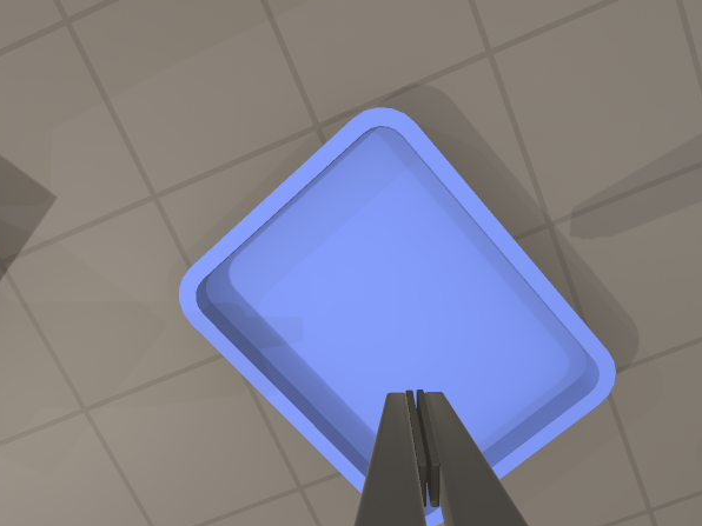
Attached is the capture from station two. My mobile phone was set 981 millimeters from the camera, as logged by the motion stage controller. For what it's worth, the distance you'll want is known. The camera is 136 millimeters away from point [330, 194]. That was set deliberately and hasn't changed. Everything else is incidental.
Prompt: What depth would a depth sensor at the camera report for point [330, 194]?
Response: 136 millimeters

